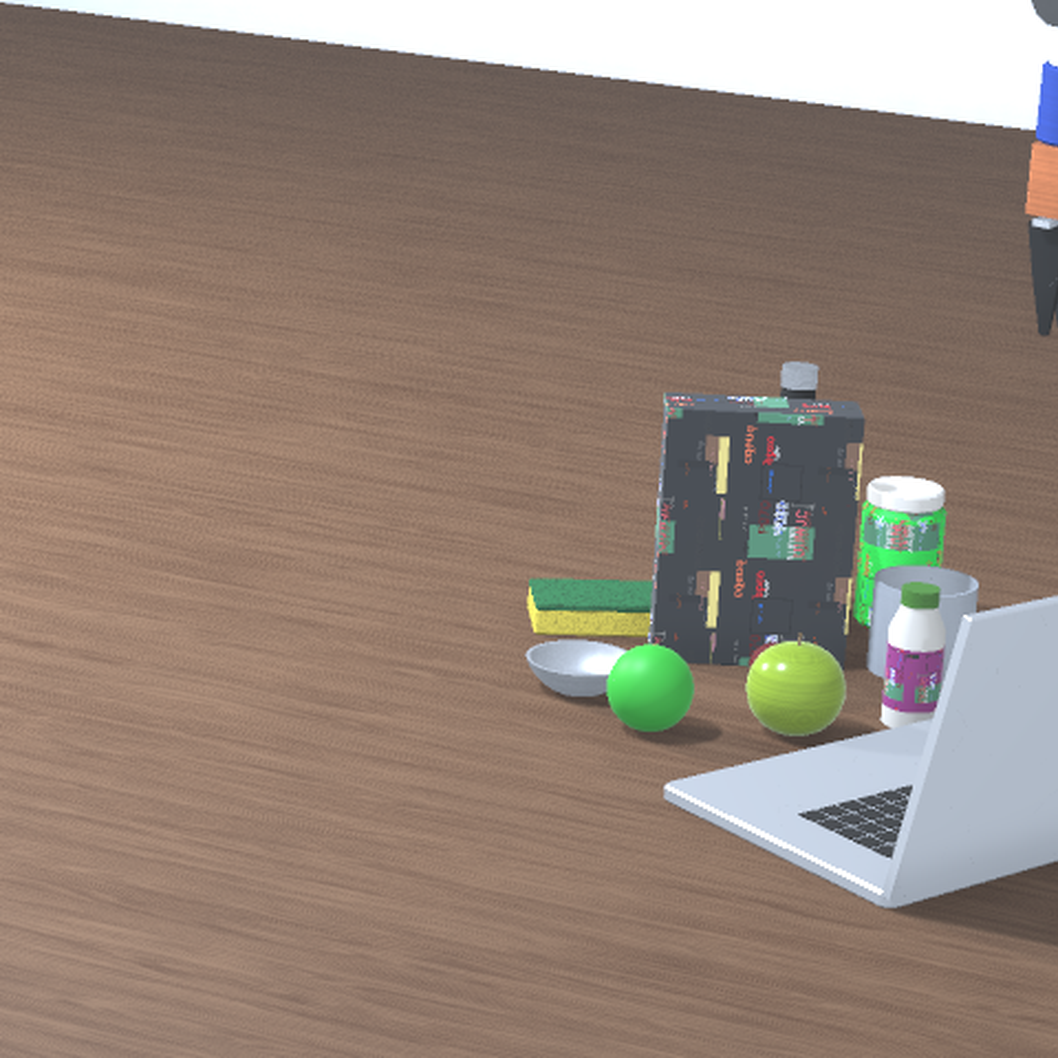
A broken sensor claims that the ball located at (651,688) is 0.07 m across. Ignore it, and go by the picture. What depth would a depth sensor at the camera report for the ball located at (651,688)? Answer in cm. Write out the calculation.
Real size ≈ 6.5 cm
Opposite edges: (619, 719), (680, 658)
Apparent size = √((680 − 619)² + (719 − 658)²) = 86 px
Focal length ≈ 3210 px
Depth = focal length × real size / apparent size = 3210 × 6.5 / 86 = 242.6 cm
